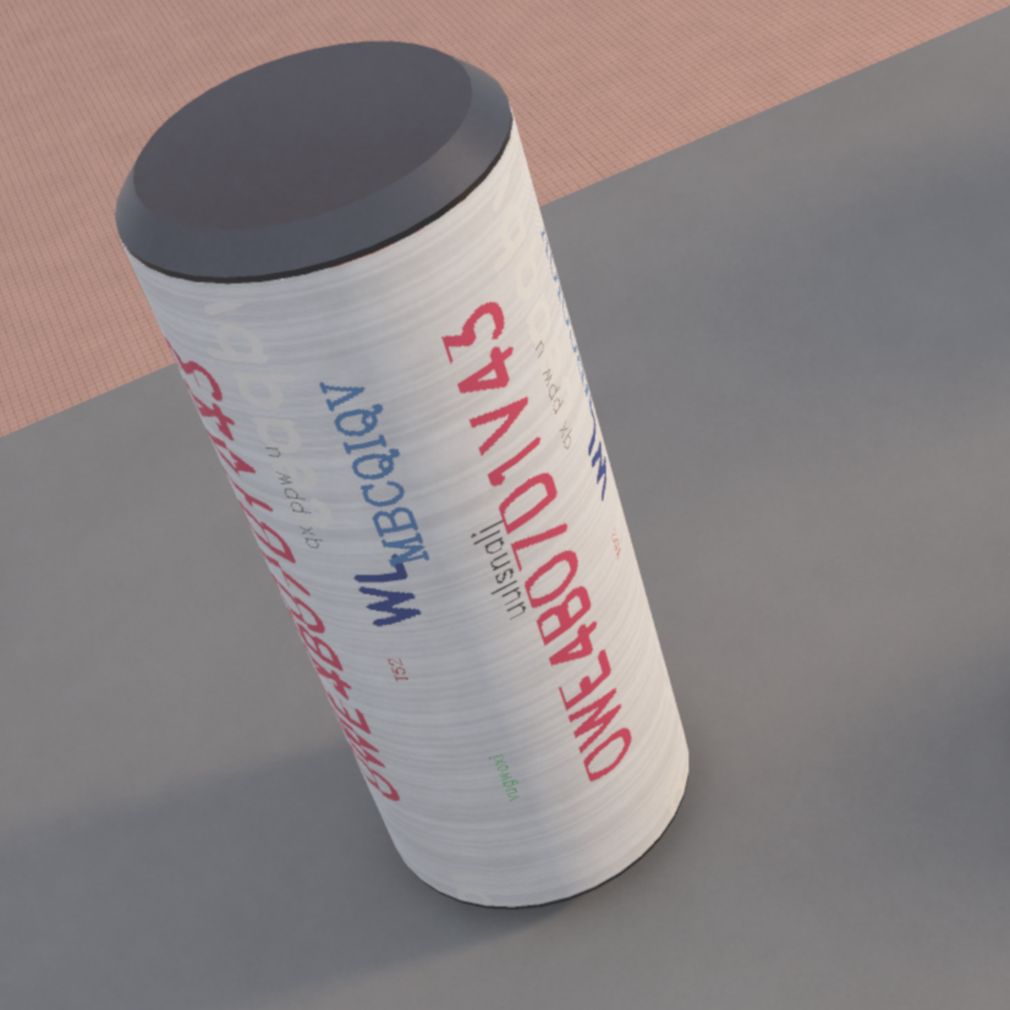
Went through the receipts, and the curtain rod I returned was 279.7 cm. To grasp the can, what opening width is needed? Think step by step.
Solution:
Depth: about 26.4 cm
Edges: (261, 552), (592, 402)
Apparent size = sqrt((592 - 261)^2 + (552 - 402)^2) = 363 px
Focal length: about 1870 px
Physical size = depth * apparent size / focal length = 26.4 * 363 / 1870 = 5.1 cm
